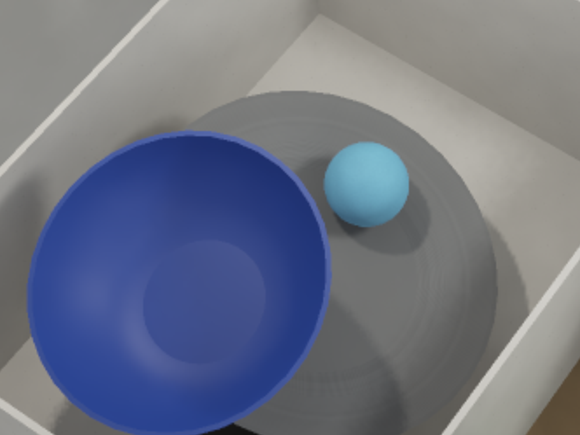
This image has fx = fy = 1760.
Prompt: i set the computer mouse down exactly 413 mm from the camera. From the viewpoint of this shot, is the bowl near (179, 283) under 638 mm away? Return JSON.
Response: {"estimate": false}

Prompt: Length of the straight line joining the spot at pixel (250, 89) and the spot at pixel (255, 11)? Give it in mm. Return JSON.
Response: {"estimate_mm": 75}

